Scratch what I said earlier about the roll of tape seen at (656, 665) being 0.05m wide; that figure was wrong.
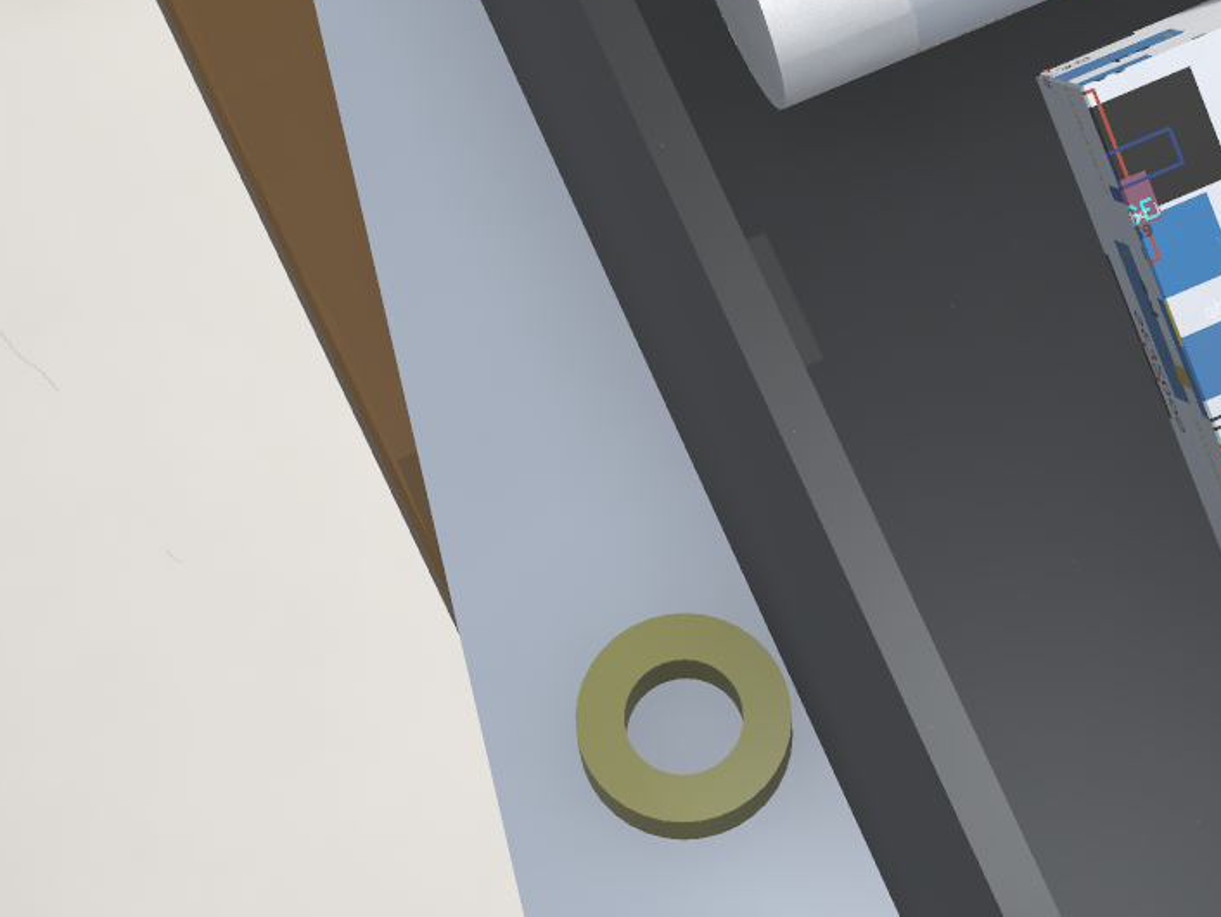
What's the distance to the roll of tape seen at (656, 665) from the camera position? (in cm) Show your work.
Physical span: about 5.7 cm
Edge pixels: (576, 725), (791, 725)
Apparent span = 791 - 576 = 215 px
Focal length: about 6630 px
Distance = focal length * physical span / apparent span = 6630 * 5.7 / 215 = 175.8 cm
